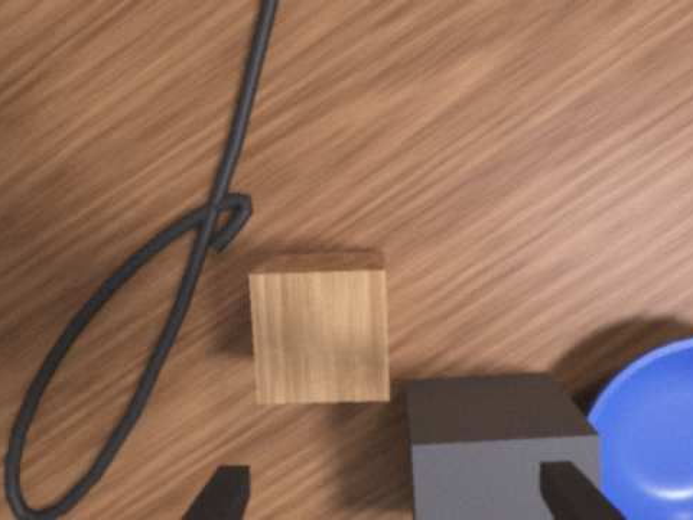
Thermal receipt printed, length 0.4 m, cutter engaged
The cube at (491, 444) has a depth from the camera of 0.187 m.
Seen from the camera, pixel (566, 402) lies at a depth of 0.211 m.
